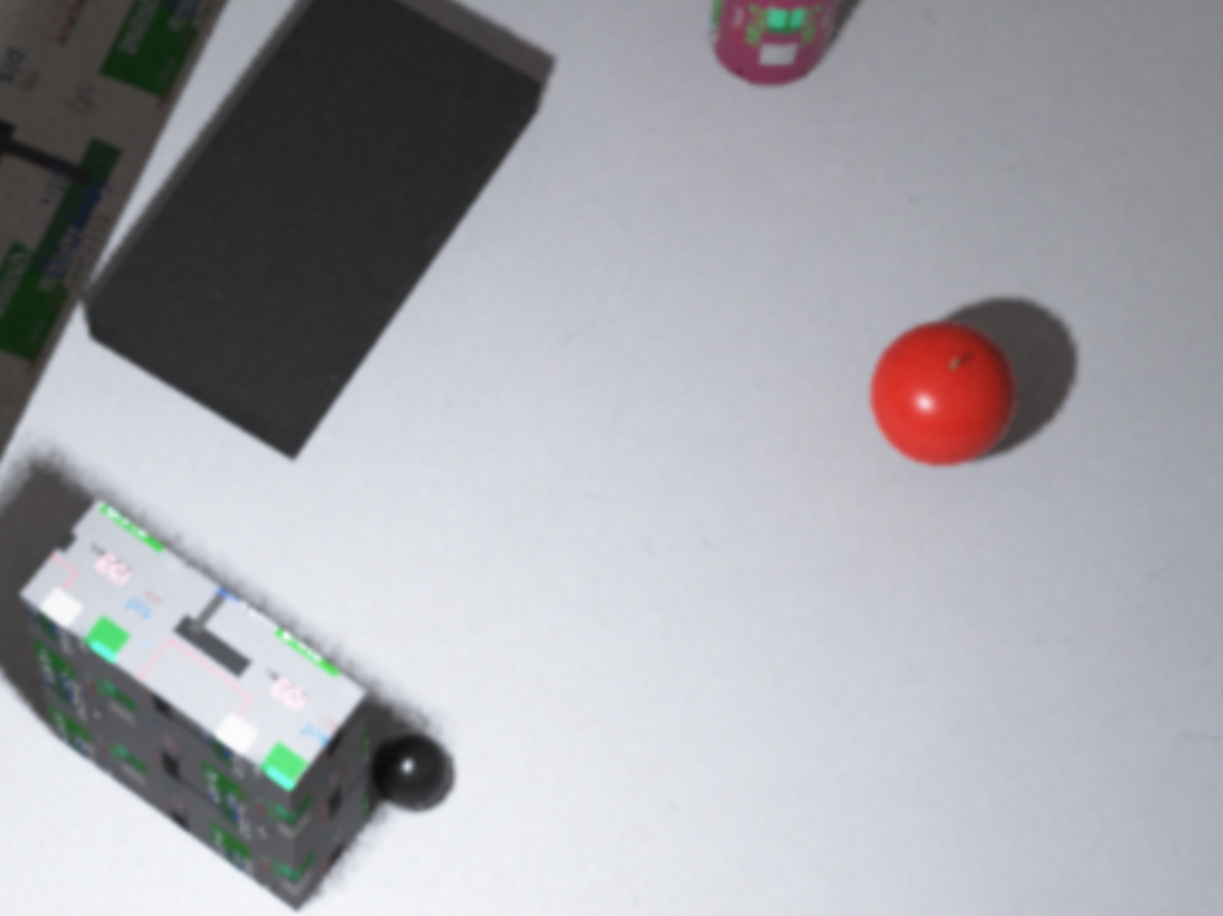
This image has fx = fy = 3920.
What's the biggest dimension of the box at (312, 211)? ~0.25m
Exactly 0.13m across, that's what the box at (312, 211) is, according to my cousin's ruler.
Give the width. 0.13m
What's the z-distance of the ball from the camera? ~1.91m
